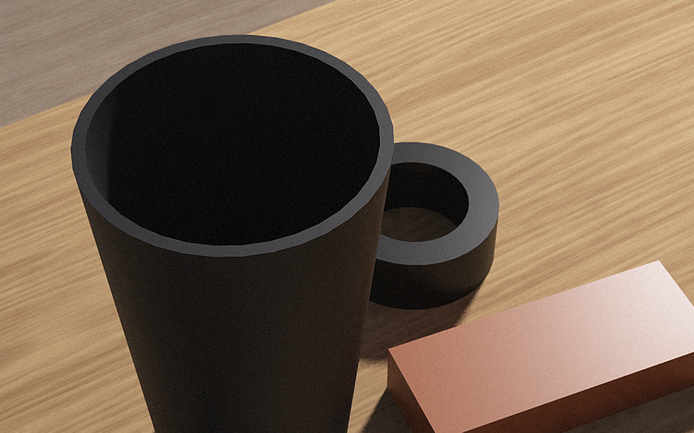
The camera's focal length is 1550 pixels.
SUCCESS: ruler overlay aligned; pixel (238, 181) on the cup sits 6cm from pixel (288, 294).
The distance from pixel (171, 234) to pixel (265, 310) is 6cm.
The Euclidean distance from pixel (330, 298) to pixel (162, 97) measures 6cm.
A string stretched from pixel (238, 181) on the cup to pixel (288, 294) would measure 6cm.
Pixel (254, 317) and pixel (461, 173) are 13cm apart.
